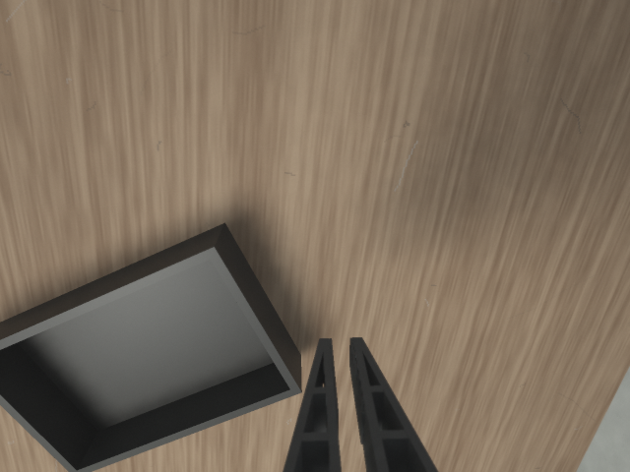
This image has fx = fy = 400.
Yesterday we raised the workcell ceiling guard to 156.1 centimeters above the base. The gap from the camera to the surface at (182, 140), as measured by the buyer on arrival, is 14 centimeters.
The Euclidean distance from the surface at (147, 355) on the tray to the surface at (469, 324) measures 14.1 centimeters.
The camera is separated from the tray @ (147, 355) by 17.2 centimeters.
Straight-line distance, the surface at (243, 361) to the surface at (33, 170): 10.9 centimeters.
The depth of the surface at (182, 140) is 14 centimeters.
